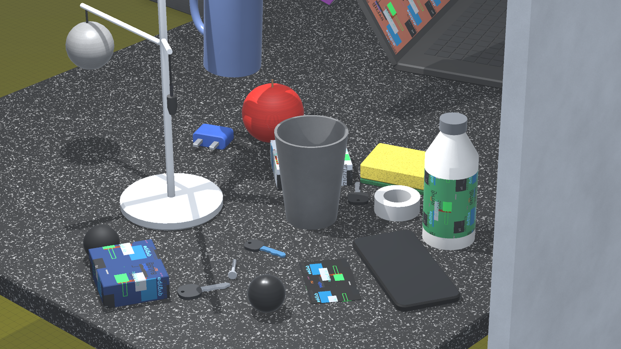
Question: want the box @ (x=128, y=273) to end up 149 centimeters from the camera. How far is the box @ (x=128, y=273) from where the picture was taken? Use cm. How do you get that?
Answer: Real size ≈ 7.6 cm
Edges: (93, 279), (164, 267)
Apparent size = sqrt((164 - 93)^2 + (279 - 267)^2) = 72 px
Focal length ≈ 1610 px
Depth = focal length * real size / apparent size = 1610 * 7.6 / 72 = 169.9 cm
